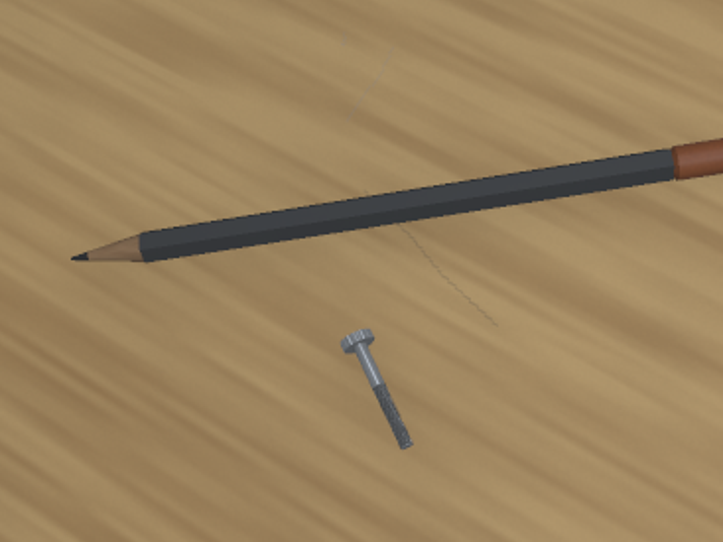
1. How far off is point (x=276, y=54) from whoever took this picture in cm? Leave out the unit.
26.1
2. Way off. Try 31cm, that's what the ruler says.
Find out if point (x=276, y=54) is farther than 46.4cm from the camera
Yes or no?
No
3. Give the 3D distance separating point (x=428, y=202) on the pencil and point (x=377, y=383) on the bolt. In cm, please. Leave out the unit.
4.8
